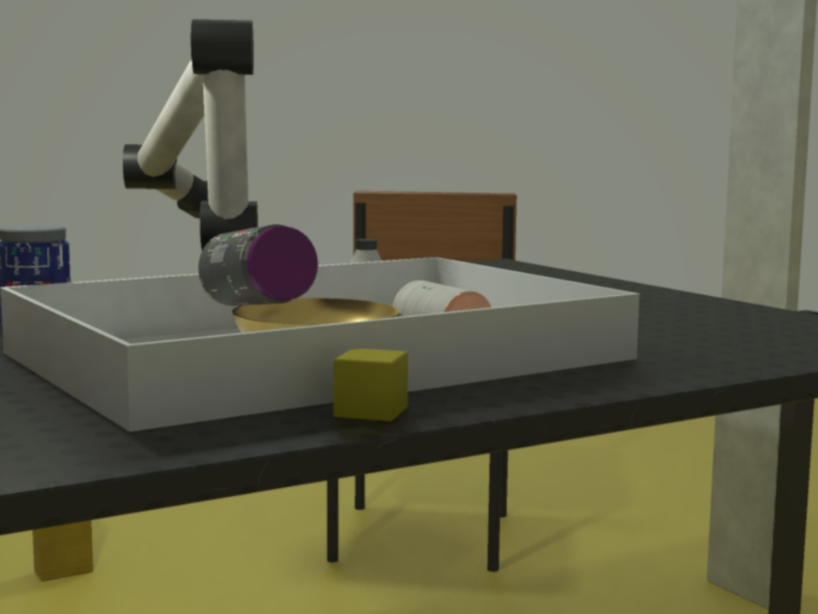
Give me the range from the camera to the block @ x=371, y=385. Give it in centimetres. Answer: 104.5
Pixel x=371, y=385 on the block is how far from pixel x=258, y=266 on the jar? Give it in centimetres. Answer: 24.7
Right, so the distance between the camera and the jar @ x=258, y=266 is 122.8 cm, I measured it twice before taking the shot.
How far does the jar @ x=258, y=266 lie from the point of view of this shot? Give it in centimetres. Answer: 122.8
